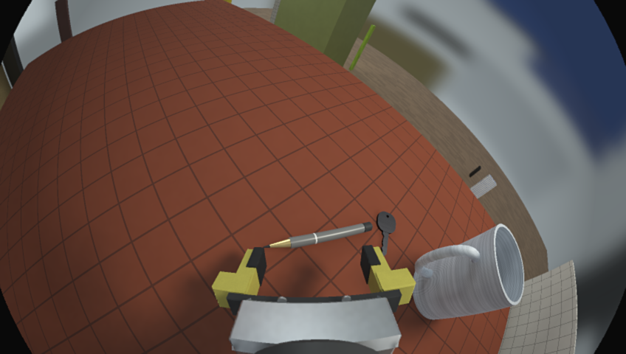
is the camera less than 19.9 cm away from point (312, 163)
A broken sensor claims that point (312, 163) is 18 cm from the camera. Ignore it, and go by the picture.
No.
